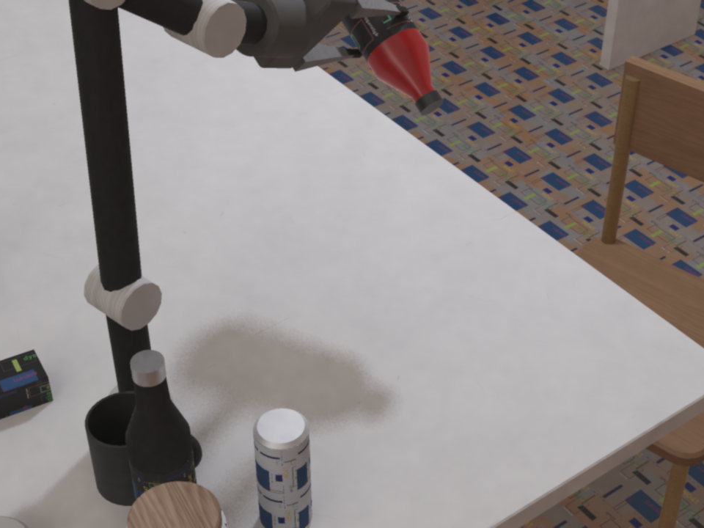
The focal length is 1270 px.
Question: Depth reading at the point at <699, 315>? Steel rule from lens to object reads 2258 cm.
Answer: I think there's been a mix-up: it looks like 2258 mm, not 2258 cm.

